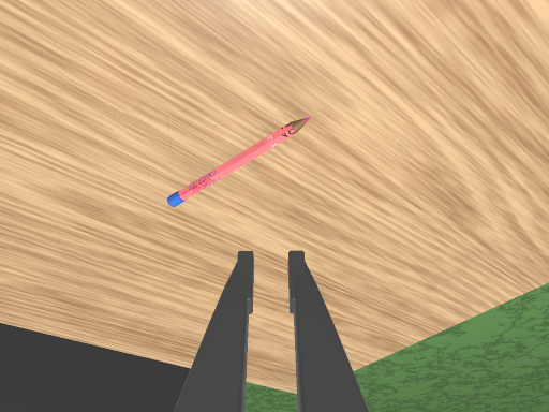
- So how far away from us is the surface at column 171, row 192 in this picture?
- 9.1 inches
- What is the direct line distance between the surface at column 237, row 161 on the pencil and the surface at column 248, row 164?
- 0.5 inches
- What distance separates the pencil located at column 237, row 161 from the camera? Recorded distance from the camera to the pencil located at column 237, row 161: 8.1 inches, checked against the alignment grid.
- 8.1 inches
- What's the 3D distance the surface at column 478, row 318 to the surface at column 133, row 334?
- 84.8 inches
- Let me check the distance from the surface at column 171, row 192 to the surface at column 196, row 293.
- 4.8 inches
